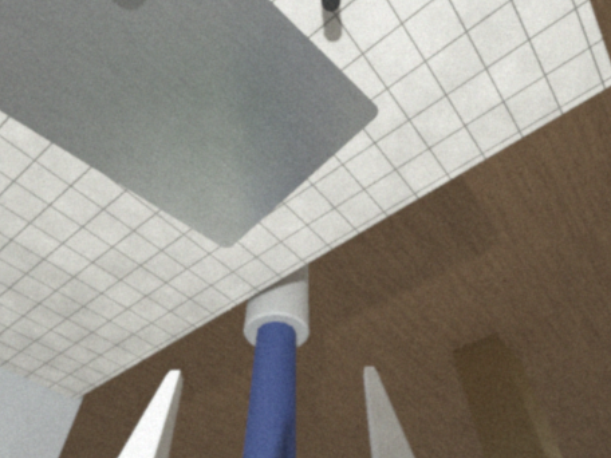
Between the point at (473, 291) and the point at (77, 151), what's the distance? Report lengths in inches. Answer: 71.6 inches
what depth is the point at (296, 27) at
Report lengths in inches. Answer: 14.7 inches
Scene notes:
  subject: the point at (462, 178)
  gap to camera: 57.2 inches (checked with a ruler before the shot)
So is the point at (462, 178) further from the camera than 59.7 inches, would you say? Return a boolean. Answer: false
